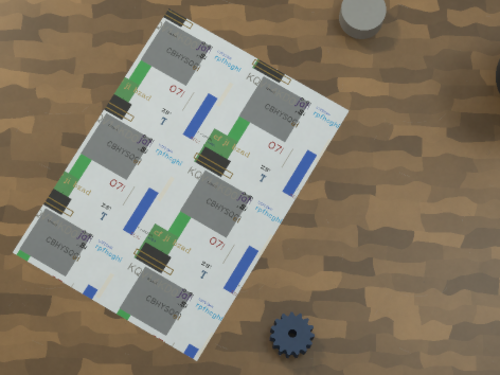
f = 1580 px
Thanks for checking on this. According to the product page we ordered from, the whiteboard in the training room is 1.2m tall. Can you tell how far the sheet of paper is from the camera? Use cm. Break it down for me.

Actual size ≈ 20.9 cm
Edges: (92, 127), (271, 236)
Size in the image = √((271 − 92)² + (236 − 127)²) = 210 px
Depth = focal length × actual size ÷ size in the image = 1580 × 20.9 ÷ 210 = 157.2 cm
